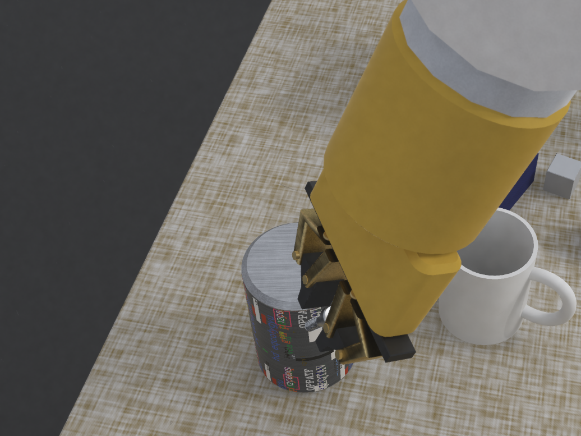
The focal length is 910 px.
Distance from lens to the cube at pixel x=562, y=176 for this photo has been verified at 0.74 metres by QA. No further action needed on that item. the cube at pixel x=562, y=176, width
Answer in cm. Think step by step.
Distance from the camera = 74.0 cm (as stated)
Endpoints: (547, 170), (578, 181)
Span in the image = √((578 − 547)² + (181 − 170)²) = 33 px
Actual span = distance from the camera × span in the image ÷ focal length = 74.0 × 33 ÷ 910 = 2.7 cm
